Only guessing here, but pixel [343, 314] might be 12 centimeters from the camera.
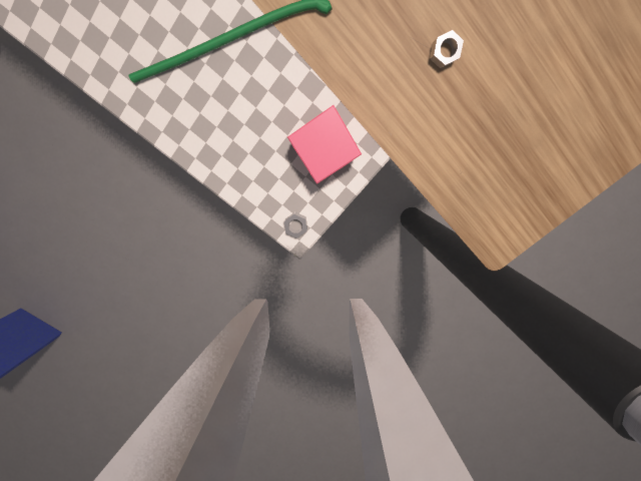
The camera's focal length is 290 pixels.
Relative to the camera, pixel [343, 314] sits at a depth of 129.6 centimeters.
